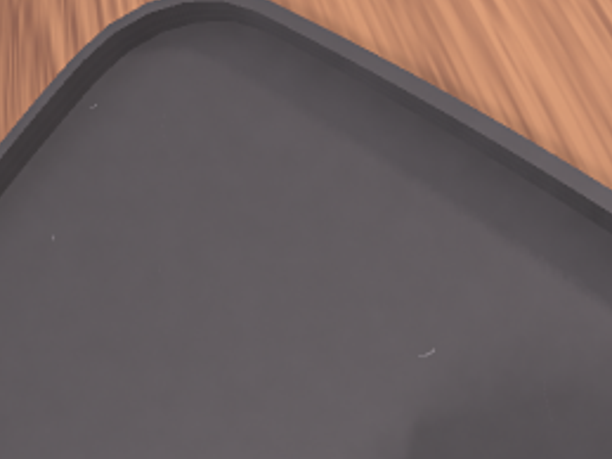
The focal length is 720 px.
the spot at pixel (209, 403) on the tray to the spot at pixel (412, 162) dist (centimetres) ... 7.4
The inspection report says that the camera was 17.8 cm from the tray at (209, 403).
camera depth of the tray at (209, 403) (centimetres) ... 17.8
